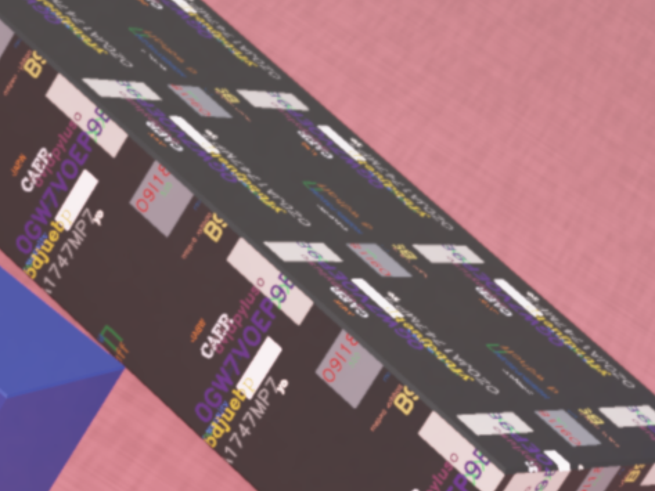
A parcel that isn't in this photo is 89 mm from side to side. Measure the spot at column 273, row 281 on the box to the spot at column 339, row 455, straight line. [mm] 35 mm or so.
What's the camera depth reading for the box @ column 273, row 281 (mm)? About 765 mm.
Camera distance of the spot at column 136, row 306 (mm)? The camera is 782 mm from the spot at column 136, row 306.
